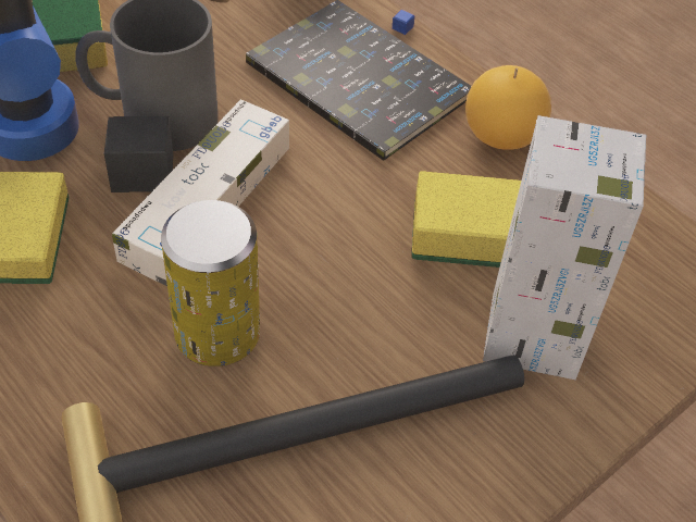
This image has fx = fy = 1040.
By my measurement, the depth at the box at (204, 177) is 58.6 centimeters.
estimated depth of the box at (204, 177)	58.6 centimeters
